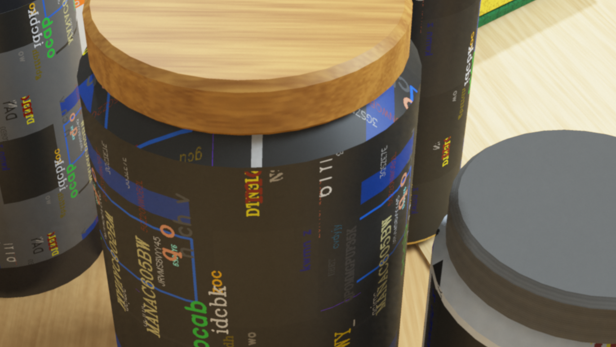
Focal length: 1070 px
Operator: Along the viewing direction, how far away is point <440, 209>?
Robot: The distance between the lens and point <440, 209> is 15.9 in.
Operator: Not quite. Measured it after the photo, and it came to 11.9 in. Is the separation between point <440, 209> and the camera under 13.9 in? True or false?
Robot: true
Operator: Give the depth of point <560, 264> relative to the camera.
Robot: The depth of point <560, 264> is 7.3 in.
